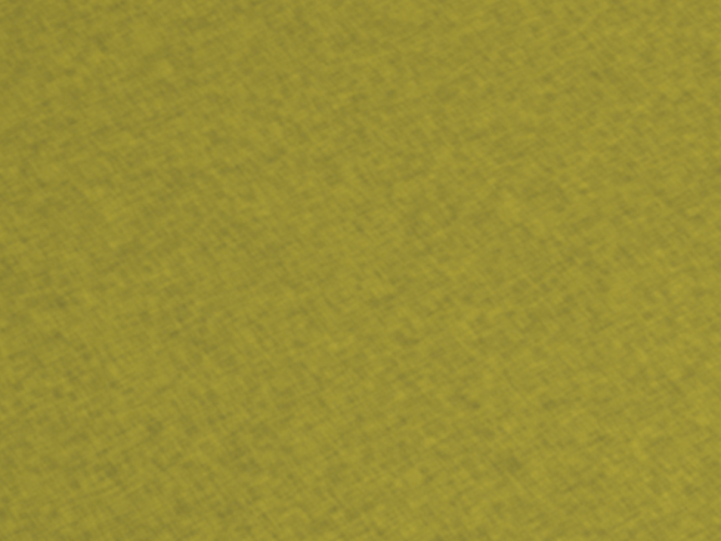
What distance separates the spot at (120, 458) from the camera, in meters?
2.15 metres.
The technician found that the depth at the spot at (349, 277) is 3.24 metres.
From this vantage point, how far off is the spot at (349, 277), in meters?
3.24 metres.
